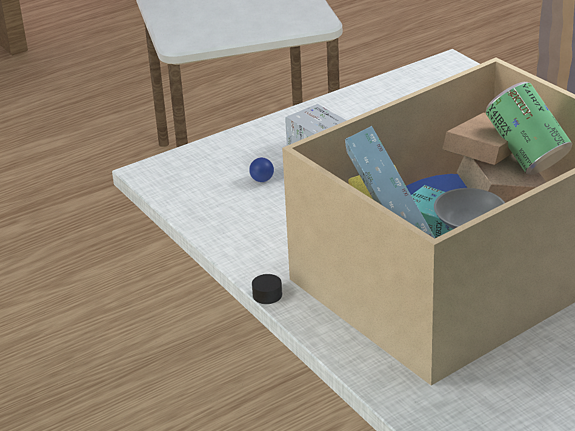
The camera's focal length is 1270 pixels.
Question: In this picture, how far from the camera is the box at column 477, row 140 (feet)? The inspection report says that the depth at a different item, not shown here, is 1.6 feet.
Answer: It's about 5.6 feet away.

